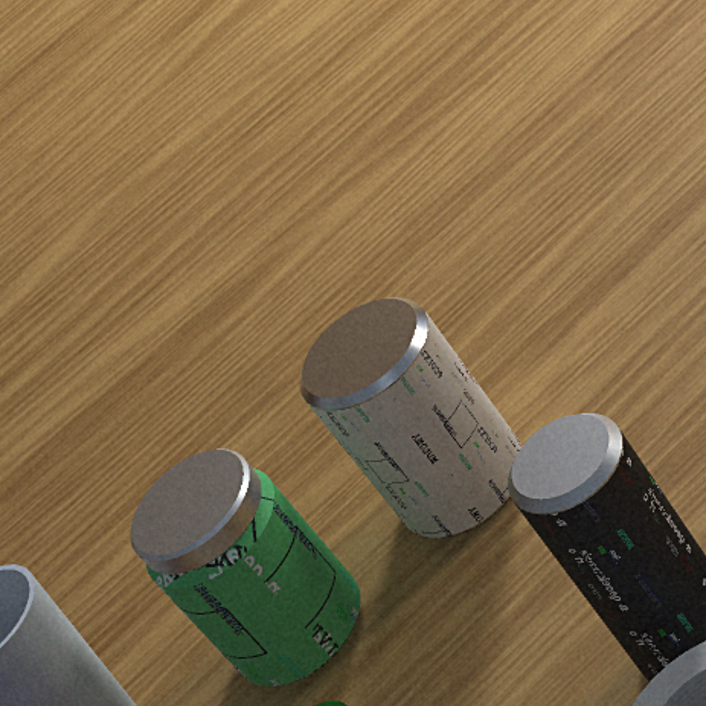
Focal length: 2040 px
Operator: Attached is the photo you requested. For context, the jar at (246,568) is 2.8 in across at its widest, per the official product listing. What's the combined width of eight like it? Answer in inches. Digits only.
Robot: 22.4
